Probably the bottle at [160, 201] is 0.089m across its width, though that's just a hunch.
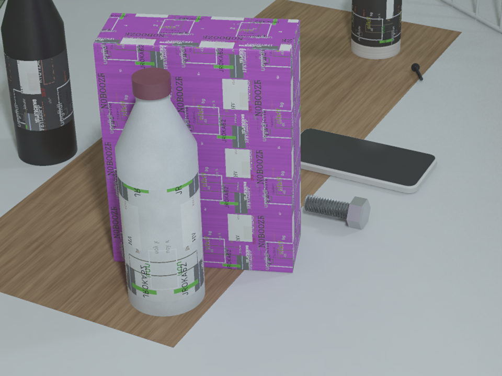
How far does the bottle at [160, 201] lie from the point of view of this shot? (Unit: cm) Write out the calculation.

Real size ≈ 6.4 cm
Edges: (118, 195), (199, 188)
Apparent size = √((199 - 118)² + (195 - 188)²) = 81 px
Focal length ≈ 1280 px
Distance = focal length × real size / apparent size = 1280 × 6.4 / 81 = 101.1 cm
